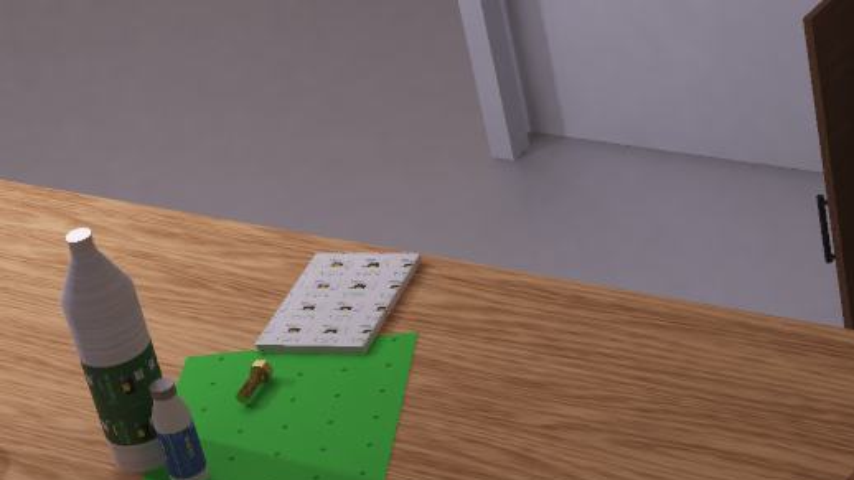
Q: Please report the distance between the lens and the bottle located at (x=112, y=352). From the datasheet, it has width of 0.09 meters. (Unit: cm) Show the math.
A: Physical span ≈ 9.0 cm (from the question)
Edge pixels: (80, 361), (149, 338)
Span in the image = √((149 - 80)² + (361 - 338)²) = 73 px
Focal length ≈ 2520 px
Distance = focal length · physical span / span in the image = 2520 · 9.0 / 73 = 310.7 cm
